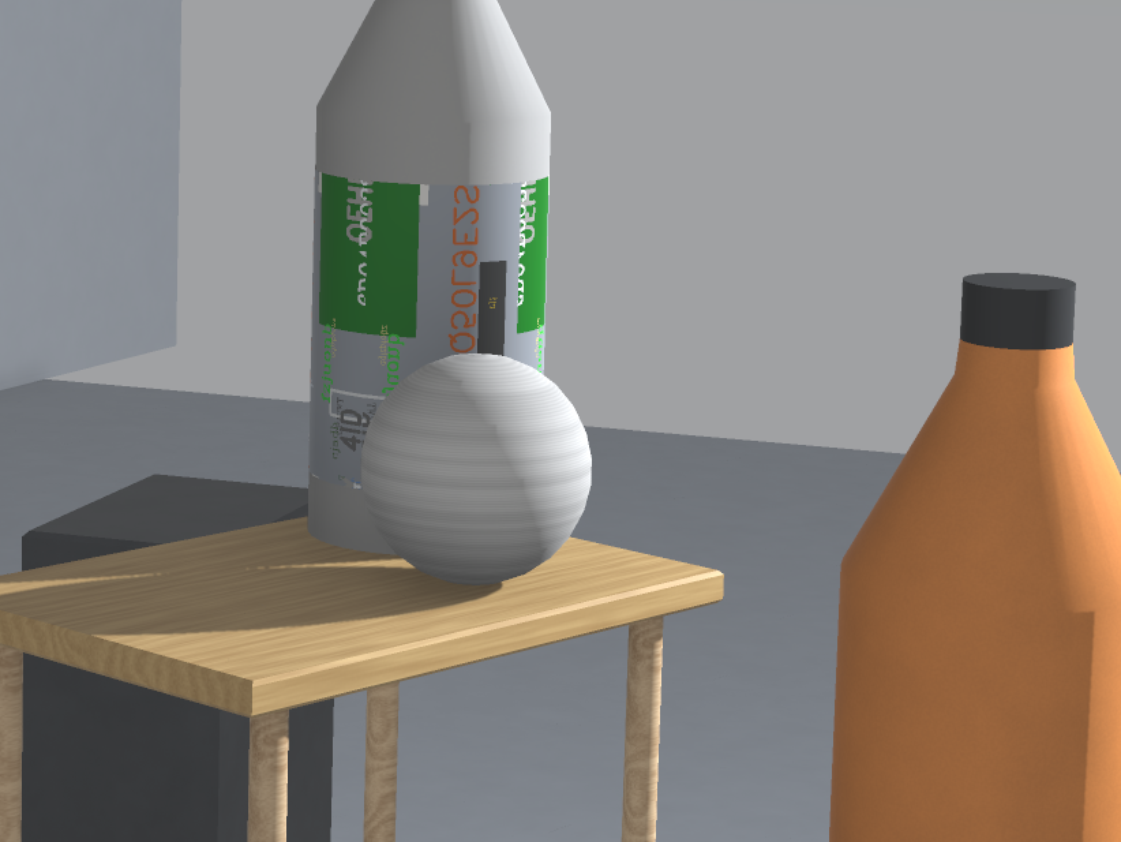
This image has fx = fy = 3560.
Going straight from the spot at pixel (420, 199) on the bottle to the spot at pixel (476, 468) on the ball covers 3 inches.
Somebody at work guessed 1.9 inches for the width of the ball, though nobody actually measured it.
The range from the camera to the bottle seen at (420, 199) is 33 inches.
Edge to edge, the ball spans 2.1 inches.
